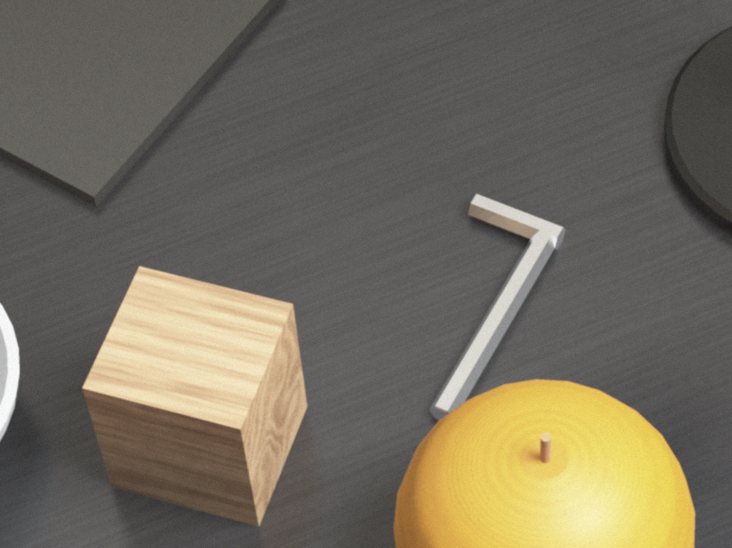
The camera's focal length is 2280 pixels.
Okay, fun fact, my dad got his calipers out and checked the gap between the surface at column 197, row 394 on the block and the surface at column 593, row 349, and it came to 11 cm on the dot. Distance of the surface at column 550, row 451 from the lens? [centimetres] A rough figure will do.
Roughly 48 cm.
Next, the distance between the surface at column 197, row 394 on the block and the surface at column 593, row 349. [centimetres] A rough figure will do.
11 cm.
